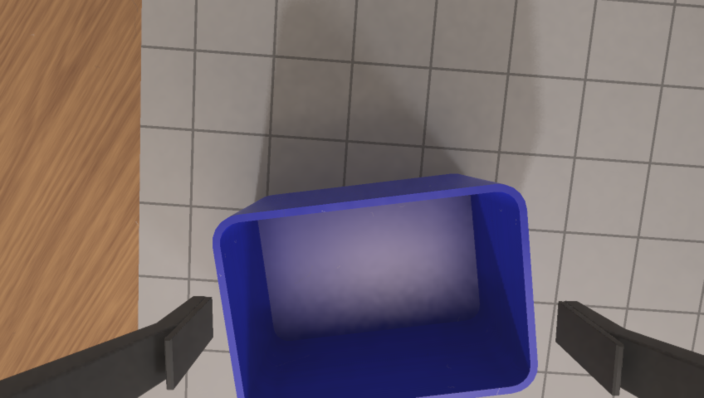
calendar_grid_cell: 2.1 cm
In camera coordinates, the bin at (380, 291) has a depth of 24.2 cm.
